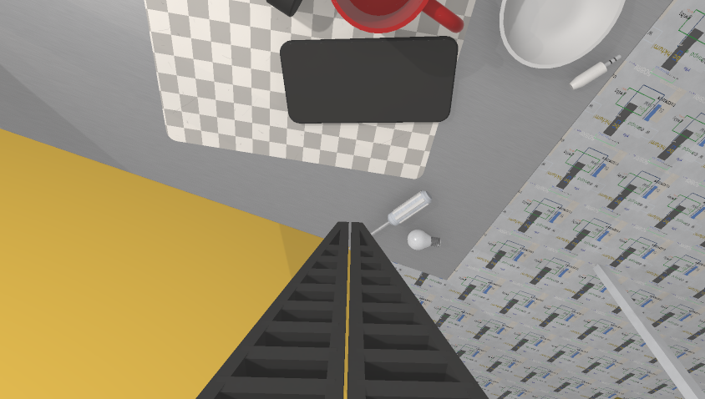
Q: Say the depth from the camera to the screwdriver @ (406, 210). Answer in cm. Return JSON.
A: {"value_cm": 38.2}
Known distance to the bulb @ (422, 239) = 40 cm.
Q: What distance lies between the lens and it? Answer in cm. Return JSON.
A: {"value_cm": 40}
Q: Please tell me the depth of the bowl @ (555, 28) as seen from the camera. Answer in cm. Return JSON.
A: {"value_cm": 28.7}
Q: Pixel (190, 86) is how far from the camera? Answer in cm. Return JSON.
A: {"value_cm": 33.7}
